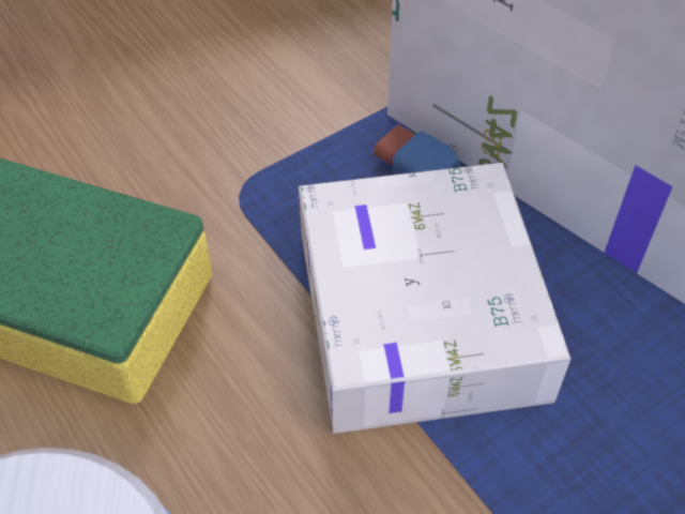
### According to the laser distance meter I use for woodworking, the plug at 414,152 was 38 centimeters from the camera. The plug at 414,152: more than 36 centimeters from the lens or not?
yes

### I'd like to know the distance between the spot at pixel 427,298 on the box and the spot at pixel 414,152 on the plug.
about 9 centimeters

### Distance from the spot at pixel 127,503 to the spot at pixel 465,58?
about 23 centimeters

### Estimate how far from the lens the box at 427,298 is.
about 31 centimeters

